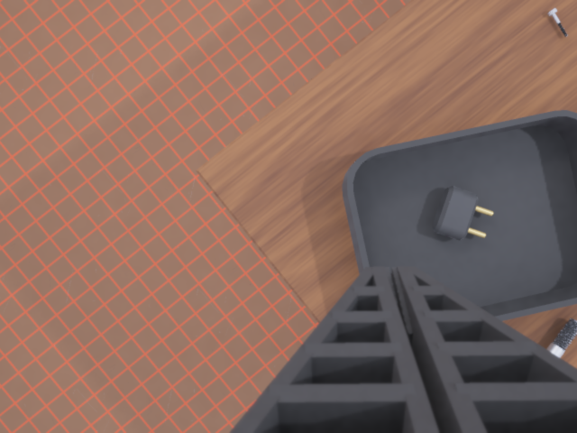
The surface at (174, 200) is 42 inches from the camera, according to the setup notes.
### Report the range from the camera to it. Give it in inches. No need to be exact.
42 inches

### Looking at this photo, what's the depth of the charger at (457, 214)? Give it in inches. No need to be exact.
14 inches

